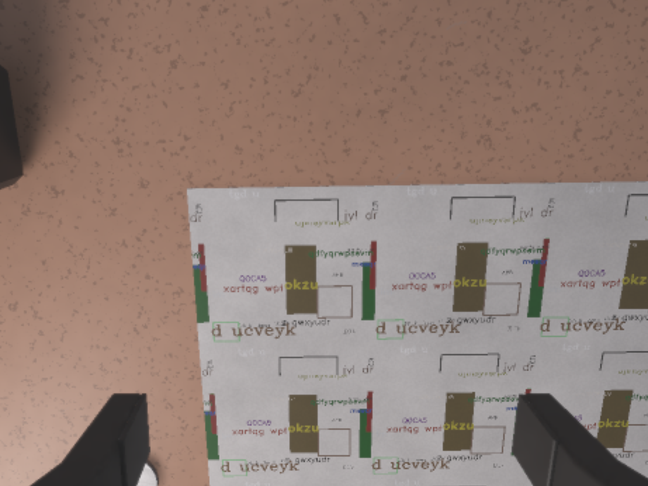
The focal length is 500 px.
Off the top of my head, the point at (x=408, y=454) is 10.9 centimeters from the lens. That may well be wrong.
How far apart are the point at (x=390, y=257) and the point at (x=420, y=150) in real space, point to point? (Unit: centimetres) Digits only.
3.5
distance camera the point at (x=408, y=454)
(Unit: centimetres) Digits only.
18.7
